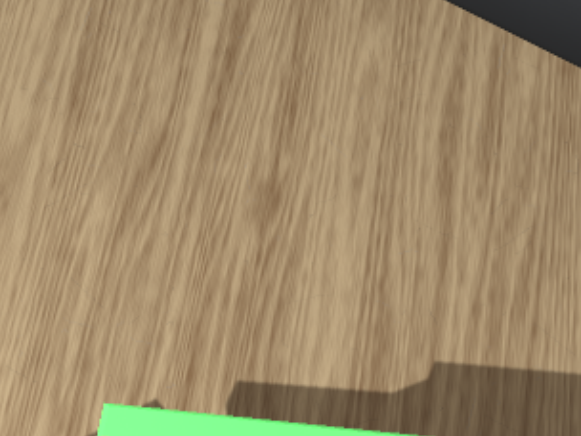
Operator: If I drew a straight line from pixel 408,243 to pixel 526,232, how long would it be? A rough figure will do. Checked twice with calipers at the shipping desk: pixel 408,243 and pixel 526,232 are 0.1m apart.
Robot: It comes to 0.1m.
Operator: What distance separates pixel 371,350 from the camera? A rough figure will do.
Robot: That's 1.5m.
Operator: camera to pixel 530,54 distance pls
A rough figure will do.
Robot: It's 1.6m away.
